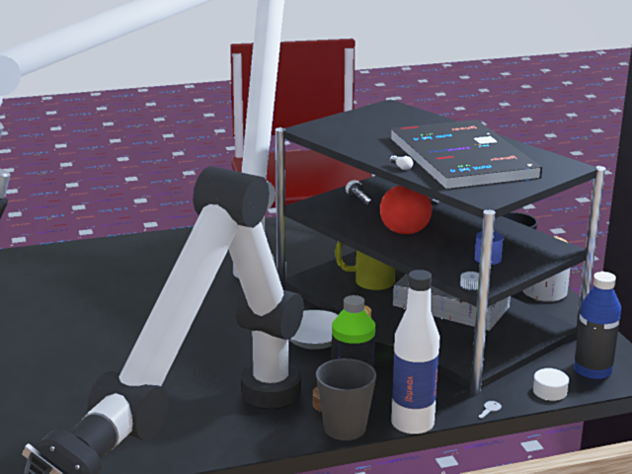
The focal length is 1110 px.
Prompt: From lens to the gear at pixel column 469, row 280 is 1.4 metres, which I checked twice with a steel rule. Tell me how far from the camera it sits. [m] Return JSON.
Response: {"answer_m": 1.4}

